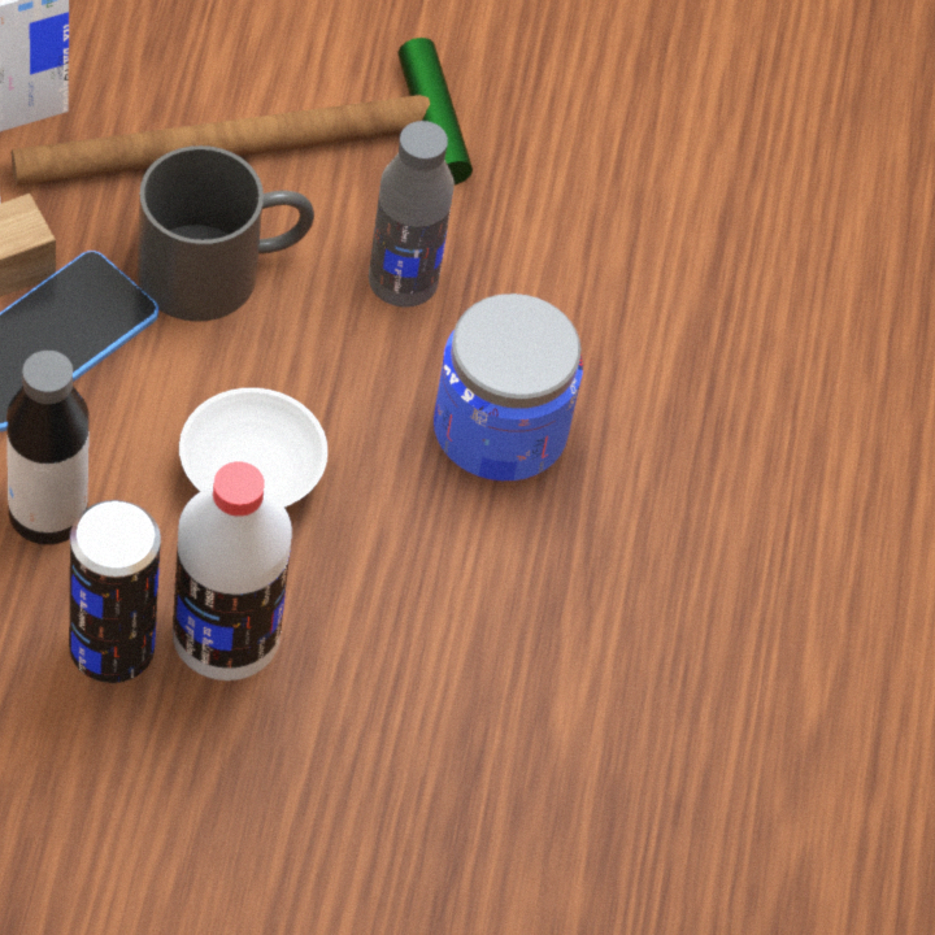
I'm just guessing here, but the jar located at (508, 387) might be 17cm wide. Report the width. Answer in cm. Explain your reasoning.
Distance ≈ 214.2 cm
Edges: (440, 375), (576, 398)
Size in pixels = √((576 − 440)² + (398 − 375)²) = 138 px
Focal length ≈ 3430 px
Real size = distance × size in pixels ÷ focal length = 214.2 × 138 ÷ 3430 = 8.6 cm
